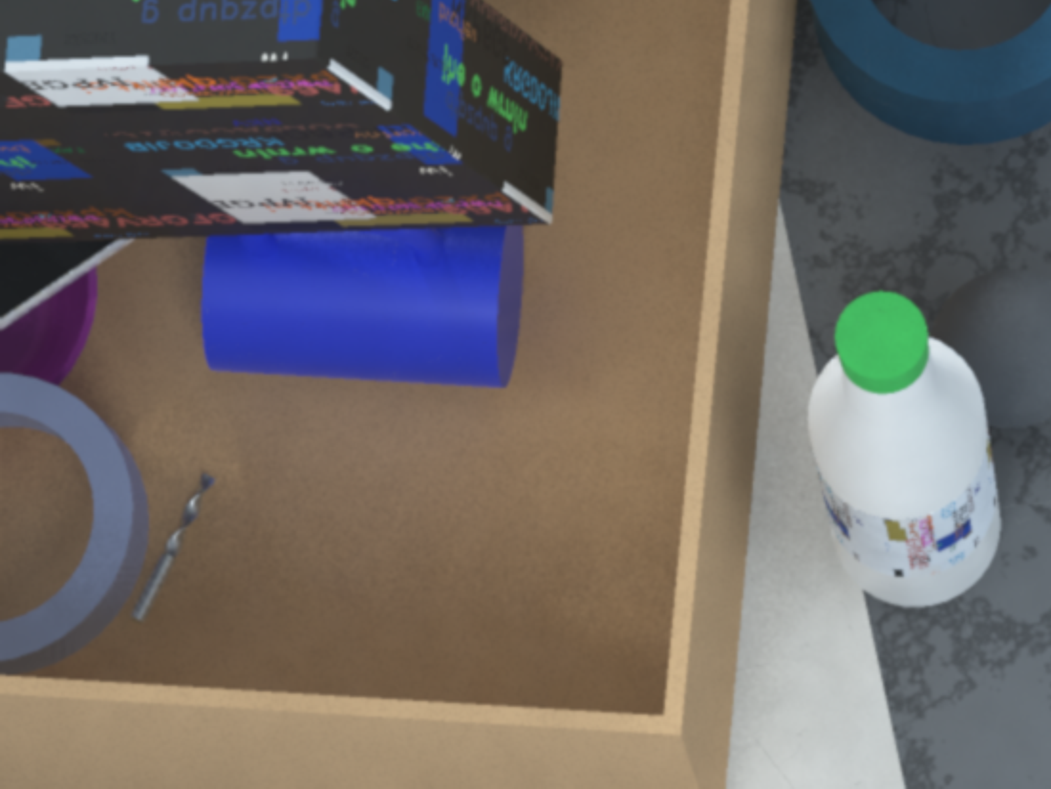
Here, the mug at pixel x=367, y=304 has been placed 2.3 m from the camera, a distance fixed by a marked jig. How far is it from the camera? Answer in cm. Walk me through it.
Depth ≈ 230.0 cm (your figure)
There's nothing to calculate: the depth is 230.0 cm.
